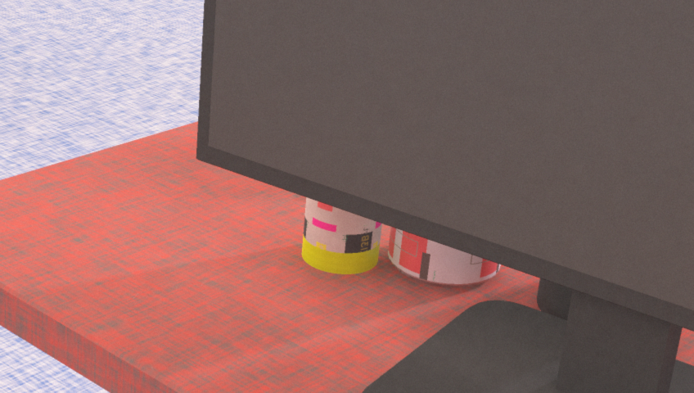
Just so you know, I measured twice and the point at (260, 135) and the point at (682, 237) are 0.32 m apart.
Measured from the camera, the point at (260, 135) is 1.02 m away.
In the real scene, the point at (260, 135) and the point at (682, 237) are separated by 0.32 m, point to point.
